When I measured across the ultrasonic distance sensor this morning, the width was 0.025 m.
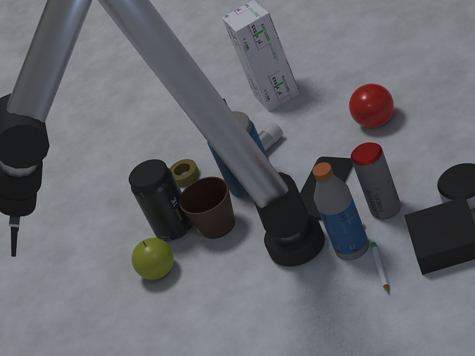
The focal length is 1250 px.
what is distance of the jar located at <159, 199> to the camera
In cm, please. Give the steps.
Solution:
True size ~ 7.6 cm
Endpoints: (141, 209), (180, 190)
Apparent size = sqrt((180 - 141)**2 + (209 - 190)**2) = 43 px
Distance = focal length * true size / apparent size = 1250 * 7.6 / 43 = 220.9 cm
